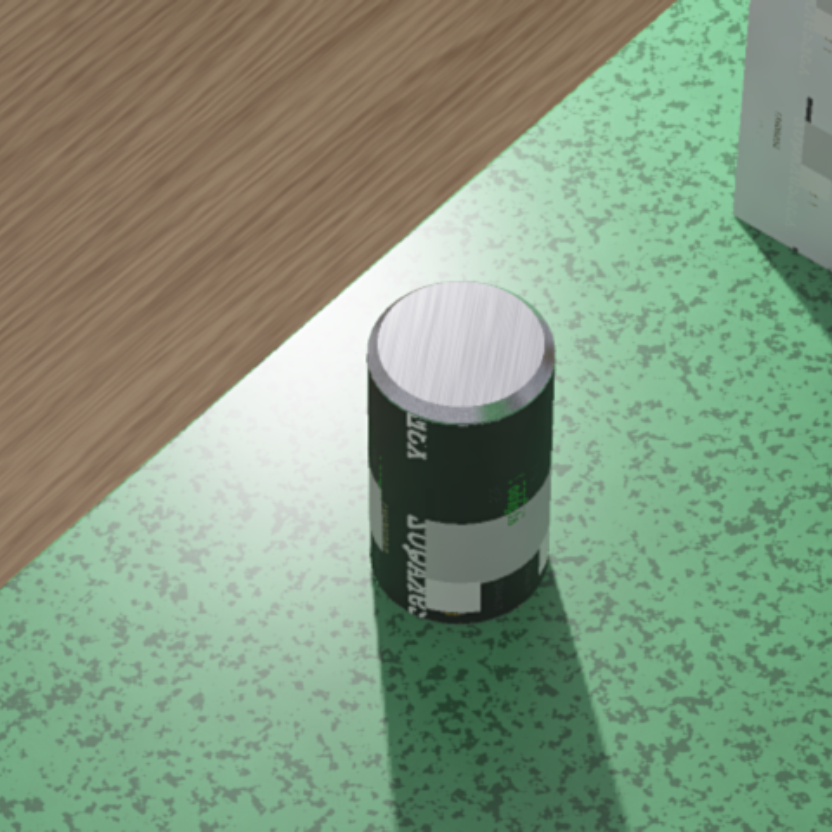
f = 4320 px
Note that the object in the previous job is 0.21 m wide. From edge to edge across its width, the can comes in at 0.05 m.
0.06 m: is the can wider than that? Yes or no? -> no
